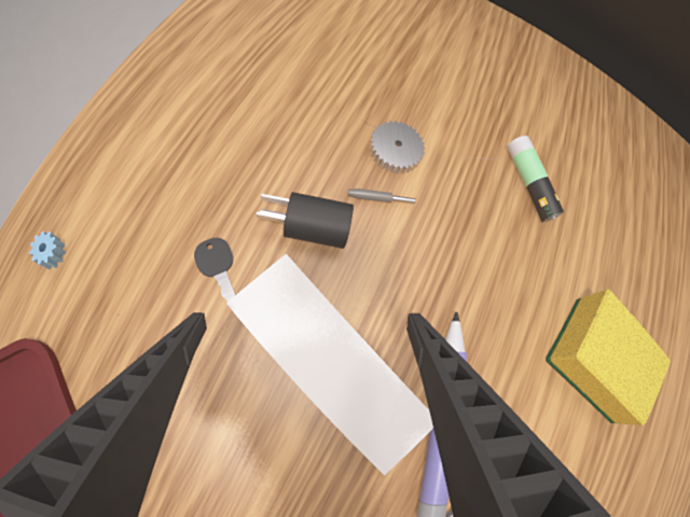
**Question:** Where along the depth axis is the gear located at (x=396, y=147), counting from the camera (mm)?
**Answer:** 287 mm

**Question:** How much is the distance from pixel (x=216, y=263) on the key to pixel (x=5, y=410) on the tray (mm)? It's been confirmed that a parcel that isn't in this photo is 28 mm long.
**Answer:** 195 mm

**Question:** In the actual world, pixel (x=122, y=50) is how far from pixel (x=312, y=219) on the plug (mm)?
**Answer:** 1535 mm

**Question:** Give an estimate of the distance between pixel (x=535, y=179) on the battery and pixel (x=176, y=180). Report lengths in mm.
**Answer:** 272 mm

